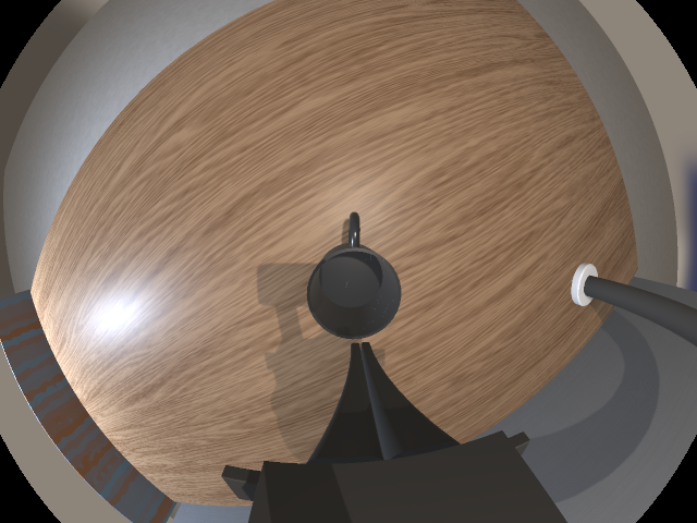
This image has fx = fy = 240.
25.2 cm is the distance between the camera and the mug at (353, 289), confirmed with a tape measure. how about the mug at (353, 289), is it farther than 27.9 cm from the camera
no

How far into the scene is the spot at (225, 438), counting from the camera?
28.2 cm

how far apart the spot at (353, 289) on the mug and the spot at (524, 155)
28.4 cm

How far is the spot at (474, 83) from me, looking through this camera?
22.6 cm

